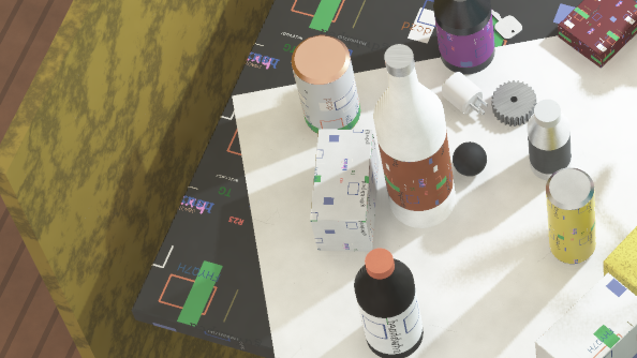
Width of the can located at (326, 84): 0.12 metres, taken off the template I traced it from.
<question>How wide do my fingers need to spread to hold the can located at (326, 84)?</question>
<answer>No need to estimate: it's 0.12 metres.</answer>
